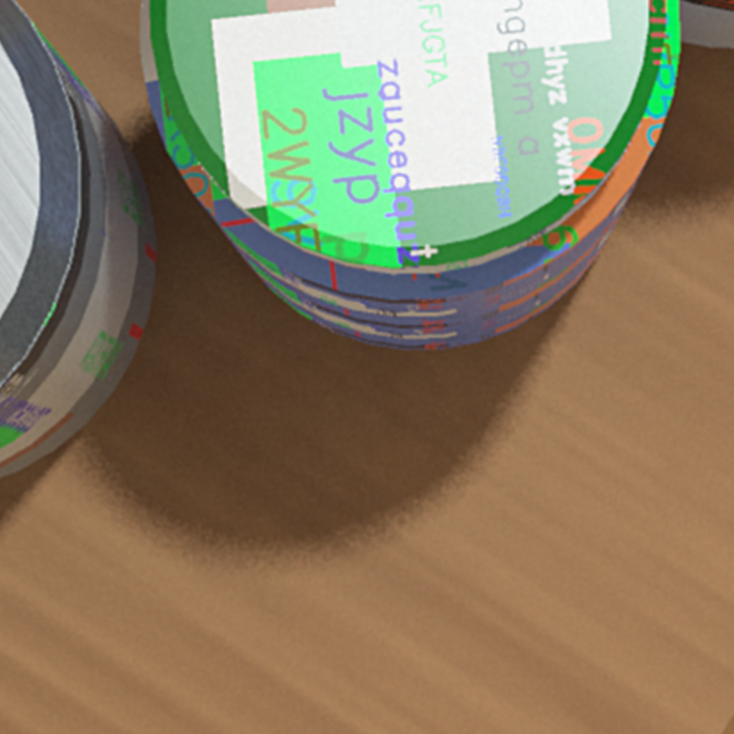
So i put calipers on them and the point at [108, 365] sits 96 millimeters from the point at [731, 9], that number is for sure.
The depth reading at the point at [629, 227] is 571 millimeters.
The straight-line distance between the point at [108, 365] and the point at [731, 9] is 96 millimeters.
